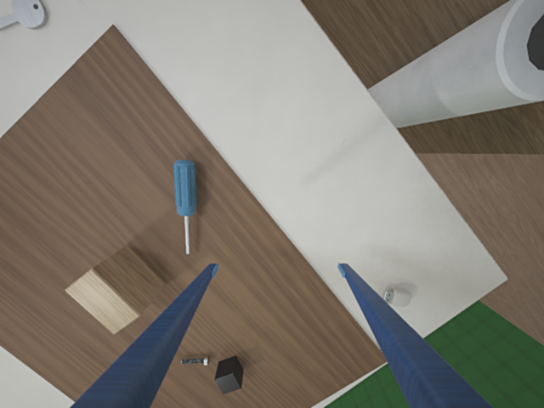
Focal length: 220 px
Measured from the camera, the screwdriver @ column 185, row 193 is 202 mm away.
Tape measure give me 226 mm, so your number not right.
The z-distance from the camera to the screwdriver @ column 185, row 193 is 226 mm.
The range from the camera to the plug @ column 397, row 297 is 271 mm.
